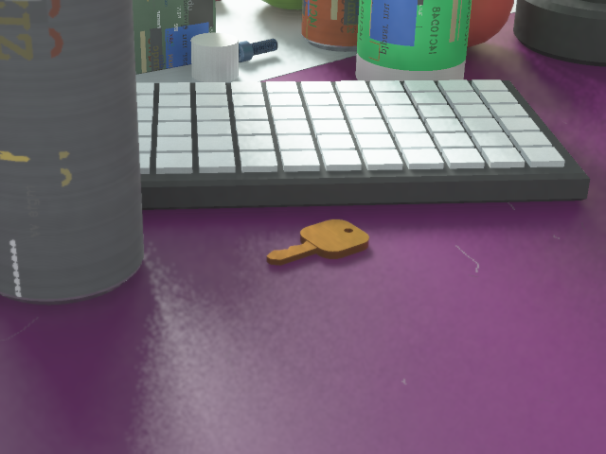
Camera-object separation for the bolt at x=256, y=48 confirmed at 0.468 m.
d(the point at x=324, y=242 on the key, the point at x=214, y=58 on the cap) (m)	0.15
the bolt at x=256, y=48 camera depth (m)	0.468
